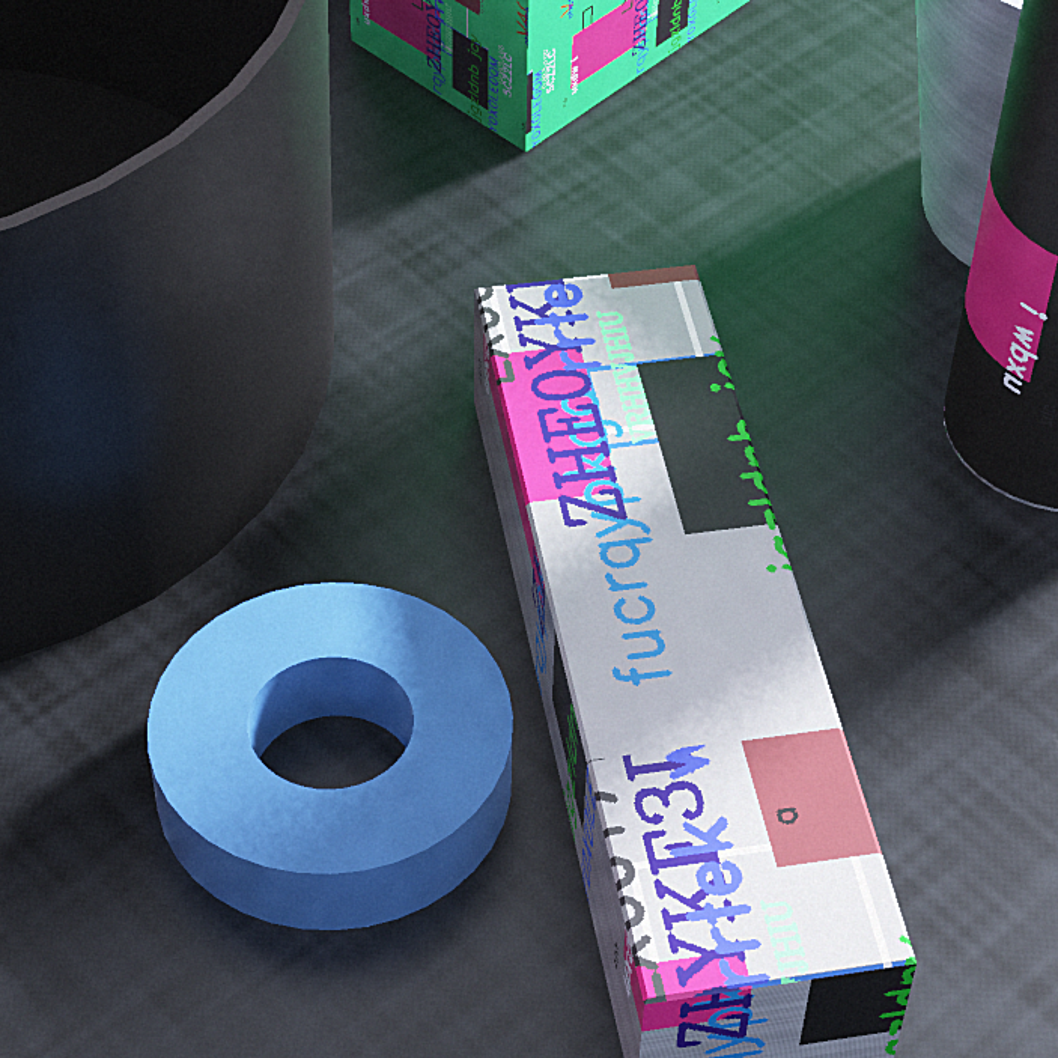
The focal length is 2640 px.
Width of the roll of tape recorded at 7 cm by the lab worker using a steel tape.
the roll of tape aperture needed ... 7 cm
